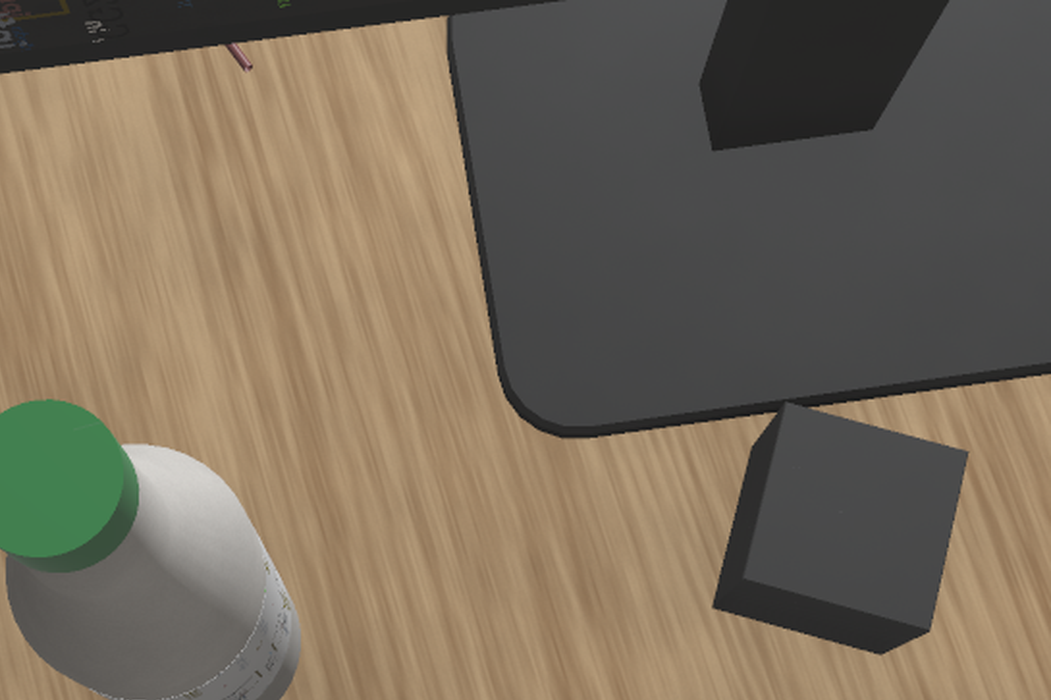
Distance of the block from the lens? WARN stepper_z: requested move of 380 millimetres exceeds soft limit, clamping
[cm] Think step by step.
Real size ~ 6.4 cm
Opposite edges: (740, 503), (945, 558)
Size in pixels = sqrt((945 - 740)**2 + (558 - 503)**2) = 212 px
Focal length ~ 1680 px
Distance = focal length * real size / size in pixels = 1680 * 6.4 / 212 = 50.7 cm
